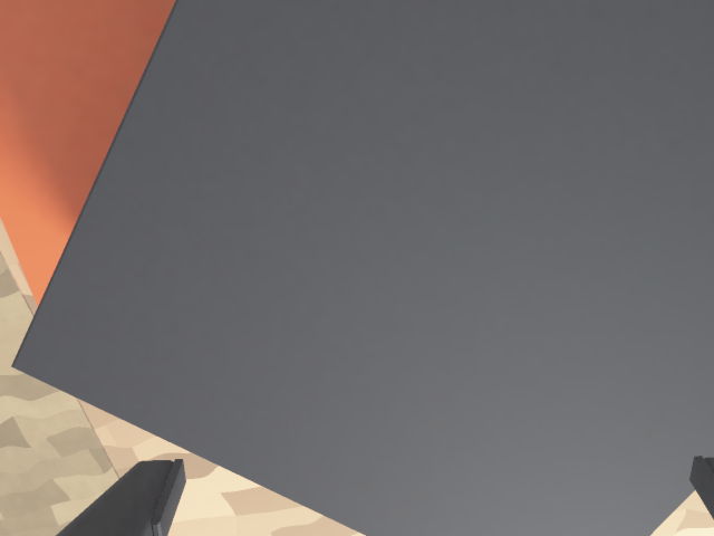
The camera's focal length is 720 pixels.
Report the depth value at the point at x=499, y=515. 214 mm
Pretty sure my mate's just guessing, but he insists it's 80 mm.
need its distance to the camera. 214 mm
